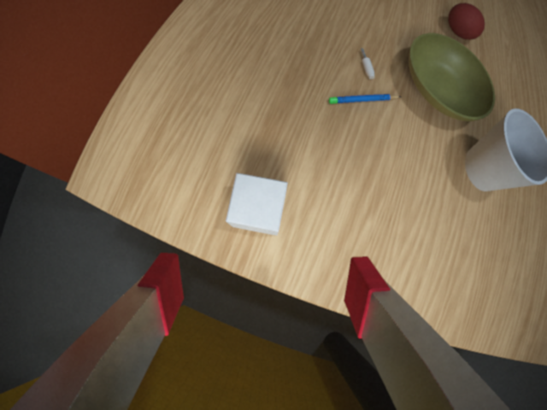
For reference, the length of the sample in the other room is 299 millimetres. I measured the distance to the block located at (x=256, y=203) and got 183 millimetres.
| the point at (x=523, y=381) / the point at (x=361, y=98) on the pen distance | 1648 millimetres |
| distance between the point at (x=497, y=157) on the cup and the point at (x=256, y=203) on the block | 194 millimetres |
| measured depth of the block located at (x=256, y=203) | 183 millimetres |
